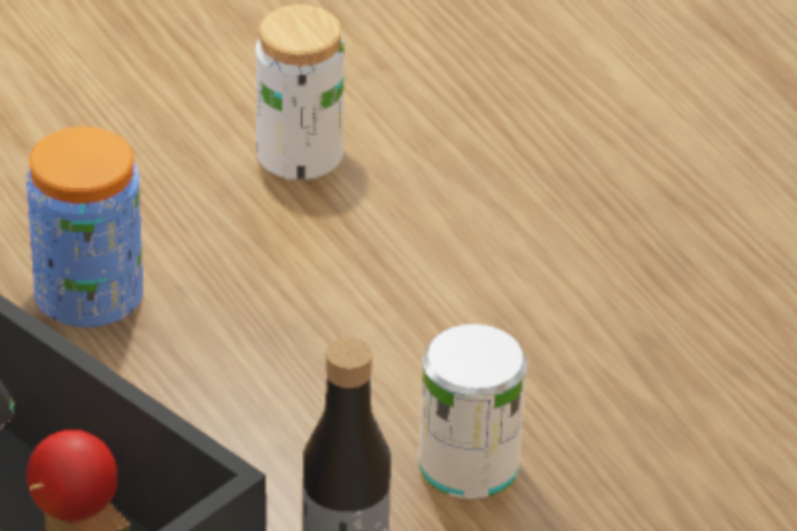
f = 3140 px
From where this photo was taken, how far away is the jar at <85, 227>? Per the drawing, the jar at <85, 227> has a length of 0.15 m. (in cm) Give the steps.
True span ≈ 15.0 cm (from the question)
Edge pixels: (80, 127), (88, 325)
Span in the image = √((88 − 80)² + (325 − 127)²) = 198 px
Depth = focal length × true span / span in the image = 3140 × 15.0 / 198 = 237.9 cm
